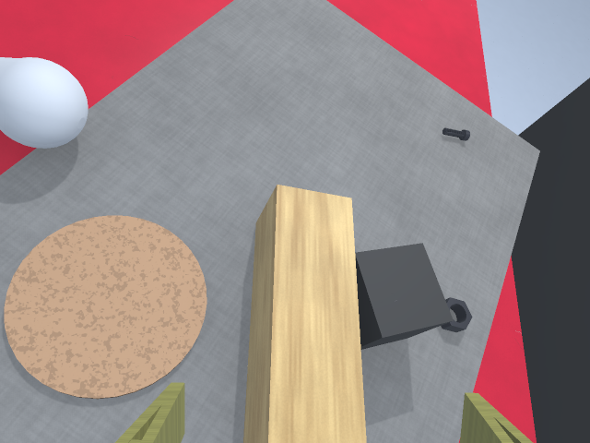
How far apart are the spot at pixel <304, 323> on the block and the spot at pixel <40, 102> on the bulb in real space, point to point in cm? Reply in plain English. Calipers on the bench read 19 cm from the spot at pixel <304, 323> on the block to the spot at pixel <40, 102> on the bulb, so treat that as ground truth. 19cm, as you mentioned.
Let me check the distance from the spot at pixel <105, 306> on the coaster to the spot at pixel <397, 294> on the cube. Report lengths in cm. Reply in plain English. It comes to 16.9cm.
